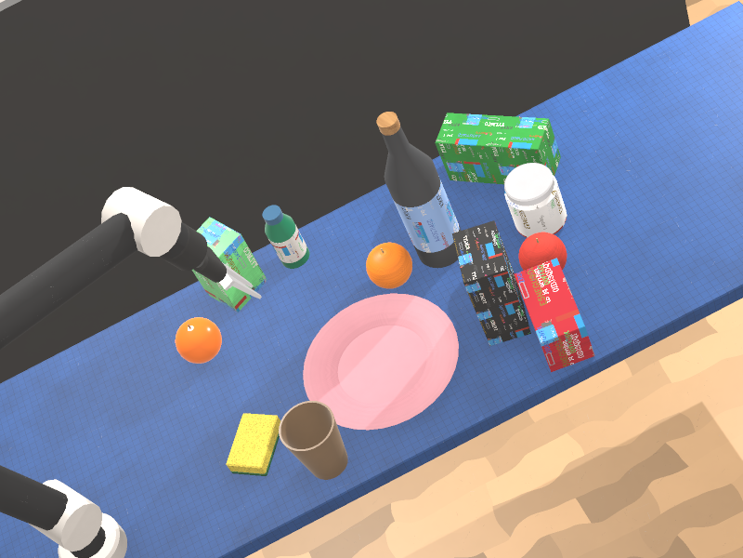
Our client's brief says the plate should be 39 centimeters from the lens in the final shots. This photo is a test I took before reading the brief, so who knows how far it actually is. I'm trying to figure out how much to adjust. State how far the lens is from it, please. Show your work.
Physical size: about 22.3 cm
Endpoints: (332, 410), (436, 306)
Size in pixels = sqrt((436 - 332)^2 + (410 - 306)^2) = 147 px
Focal length: about 1570 px
Distance = focal length * physical size / size in pixels = 1570 * 22.3 / 147 = 238.2 cm
